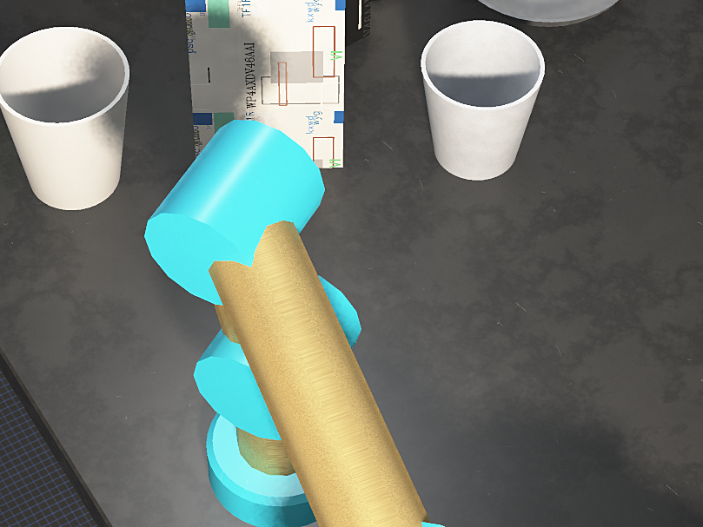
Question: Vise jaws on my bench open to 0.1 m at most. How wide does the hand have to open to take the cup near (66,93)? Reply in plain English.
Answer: It's about 0.08 m across.

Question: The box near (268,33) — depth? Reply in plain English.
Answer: 1.37 m from the camera.

